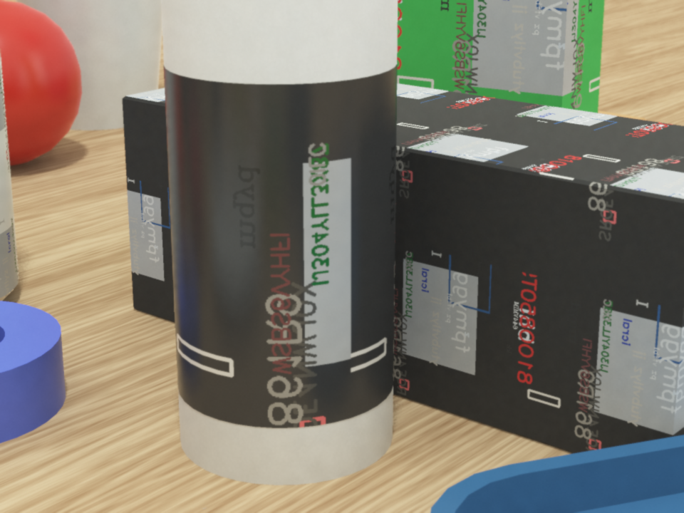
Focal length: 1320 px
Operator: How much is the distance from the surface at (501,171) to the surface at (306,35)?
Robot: 7 cm
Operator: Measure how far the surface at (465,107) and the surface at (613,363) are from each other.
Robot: 11 cm
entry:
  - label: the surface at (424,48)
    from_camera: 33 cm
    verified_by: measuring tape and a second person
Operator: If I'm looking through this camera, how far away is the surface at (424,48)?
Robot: 33 cm
